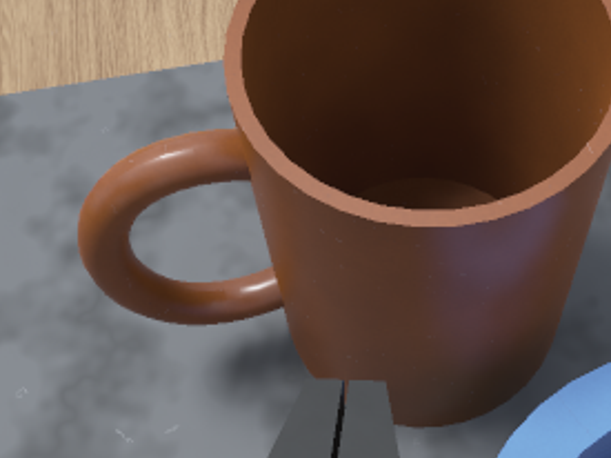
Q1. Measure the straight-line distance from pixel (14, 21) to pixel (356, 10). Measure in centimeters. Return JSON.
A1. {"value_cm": 129.8}

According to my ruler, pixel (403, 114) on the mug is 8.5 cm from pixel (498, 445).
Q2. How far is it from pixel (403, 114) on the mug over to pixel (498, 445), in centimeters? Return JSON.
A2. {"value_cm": 8.5}

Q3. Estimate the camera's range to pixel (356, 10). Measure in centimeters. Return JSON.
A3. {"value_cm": 21.6}

